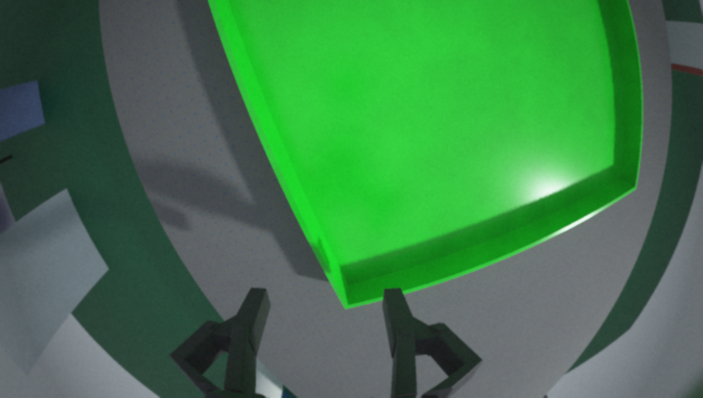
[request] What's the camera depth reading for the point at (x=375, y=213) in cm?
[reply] The camera is 14.8 centimeters from the point at (x=375, y=213).
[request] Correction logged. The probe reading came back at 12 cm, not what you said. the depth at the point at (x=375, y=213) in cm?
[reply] Depth: 12 centimeters.
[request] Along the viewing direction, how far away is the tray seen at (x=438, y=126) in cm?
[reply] 10.3 centimeters.
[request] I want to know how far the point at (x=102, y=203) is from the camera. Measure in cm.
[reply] It's 84 centimeters away.
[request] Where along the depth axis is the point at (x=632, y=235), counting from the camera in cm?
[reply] The camera is 14 centimeters from the point at (x=632, y=235).
